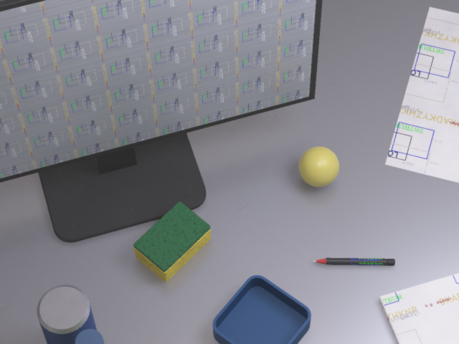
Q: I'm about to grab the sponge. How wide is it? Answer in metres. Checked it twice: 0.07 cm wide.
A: Roughly 0.07 m. The 0.07 cm figure must have the wrong number or unit.
